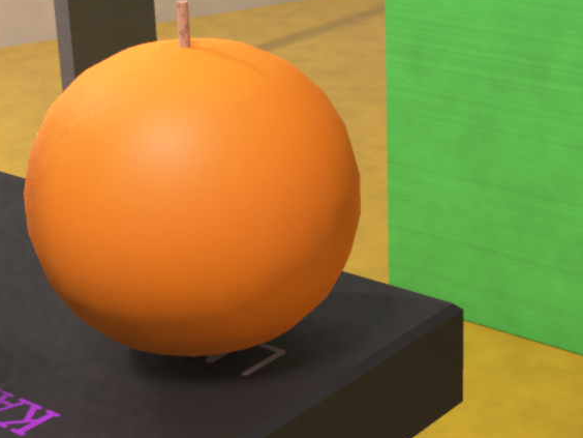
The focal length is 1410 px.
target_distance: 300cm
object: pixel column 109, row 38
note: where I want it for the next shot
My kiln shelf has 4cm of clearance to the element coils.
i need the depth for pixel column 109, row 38 296.6cm
